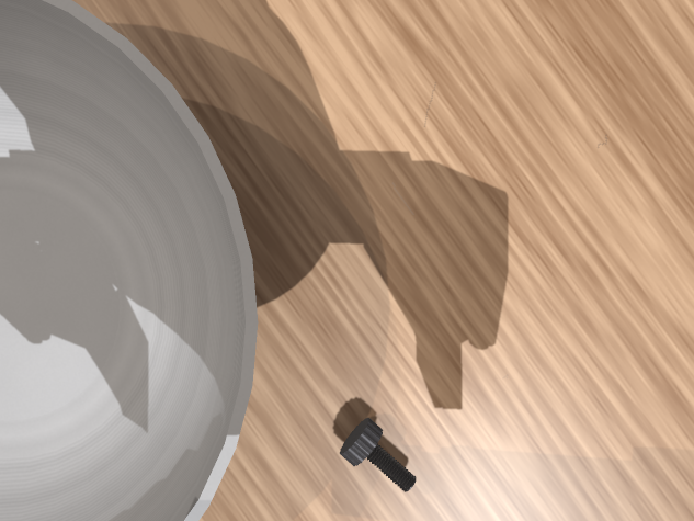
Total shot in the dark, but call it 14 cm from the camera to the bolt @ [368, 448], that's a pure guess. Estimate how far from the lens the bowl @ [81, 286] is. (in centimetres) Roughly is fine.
Maybe 17 cm.
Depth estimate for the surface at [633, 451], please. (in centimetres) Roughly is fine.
Its depth is about 17 cm.
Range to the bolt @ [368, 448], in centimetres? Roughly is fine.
The camera is 16 cm from the bolt @ [368, 448].
